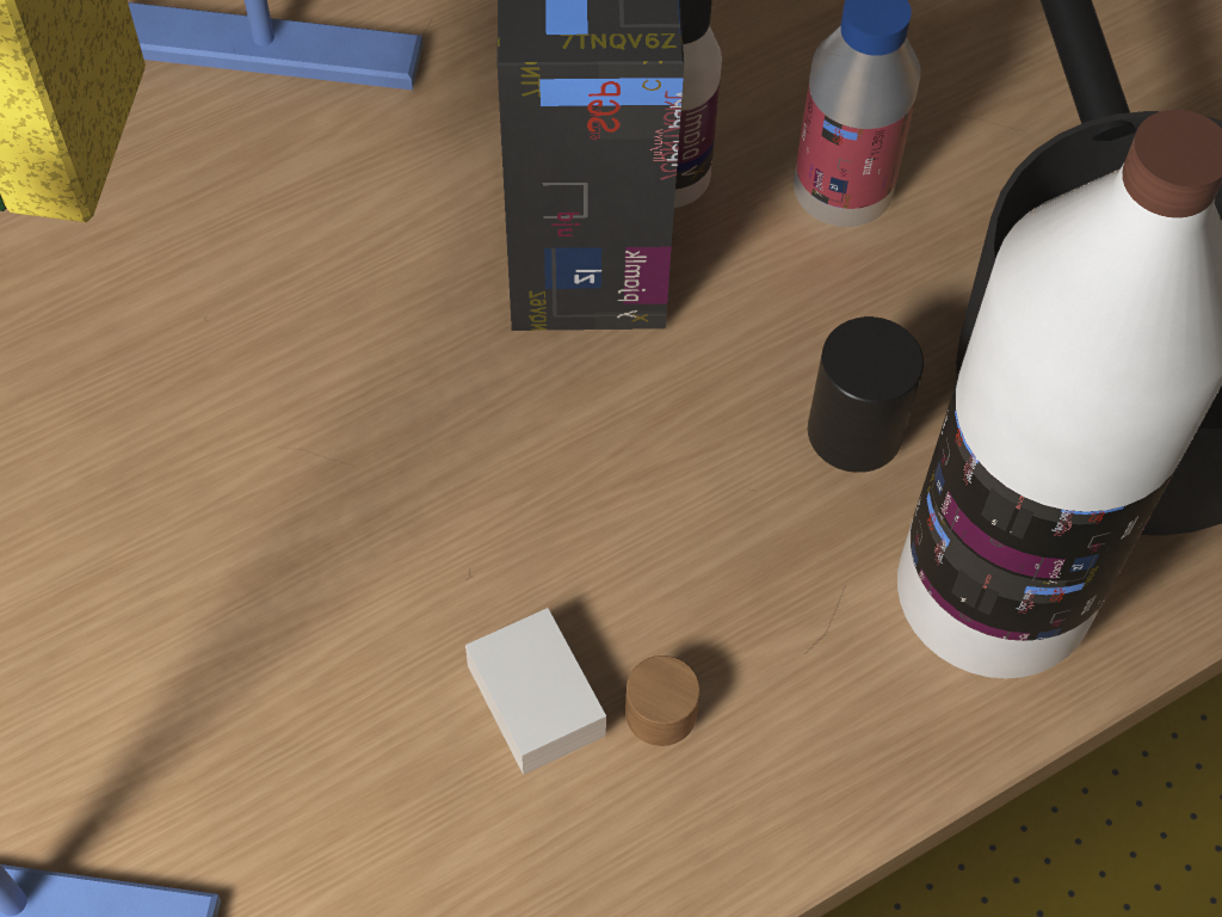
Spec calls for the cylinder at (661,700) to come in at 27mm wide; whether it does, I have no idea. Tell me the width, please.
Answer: 29mm
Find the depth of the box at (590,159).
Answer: 822mm
